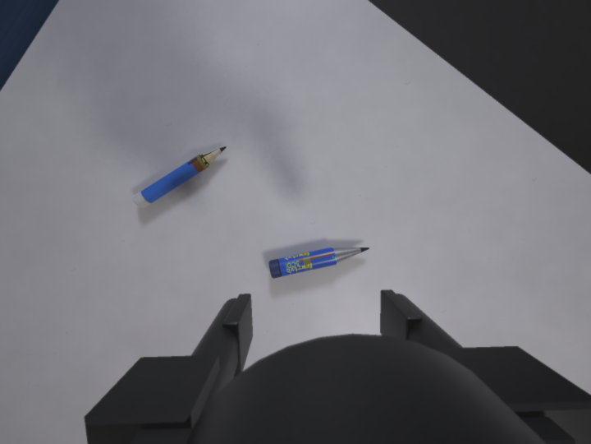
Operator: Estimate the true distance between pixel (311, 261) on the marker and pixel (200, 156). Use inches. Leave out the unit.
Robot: 5
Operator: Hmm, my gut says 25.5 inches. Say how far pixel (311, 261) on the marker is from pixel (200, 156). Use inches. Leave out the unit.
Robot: 5
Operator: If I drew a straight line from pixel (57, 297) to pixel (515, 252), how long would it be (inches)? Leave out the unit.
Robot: 16.5
